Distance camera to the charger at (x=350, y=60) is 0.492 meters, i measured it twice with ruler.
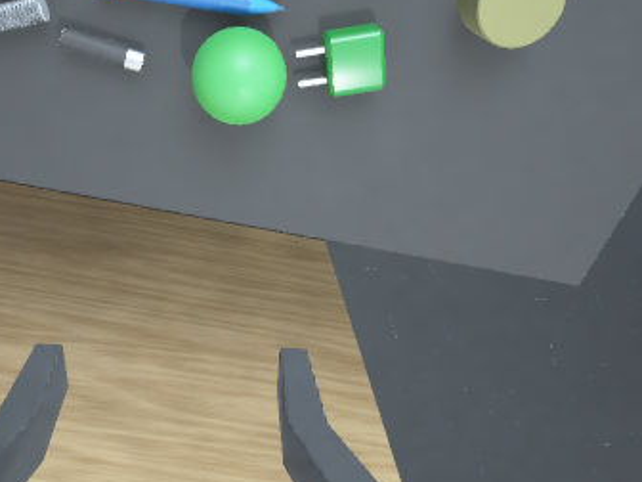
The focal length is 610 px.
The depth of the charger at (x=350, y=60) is 0.492 meters.
